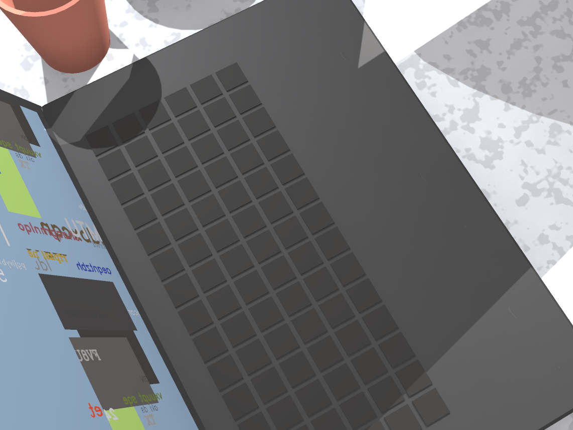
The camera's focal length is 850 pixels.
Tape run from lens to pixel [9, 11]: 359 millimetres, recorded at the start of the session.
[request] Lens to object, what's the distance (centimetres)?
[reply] 35.9 centimeters
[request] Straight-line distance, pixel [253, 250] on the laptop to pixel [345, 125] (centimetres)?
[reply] approximately 7.4 centimeters
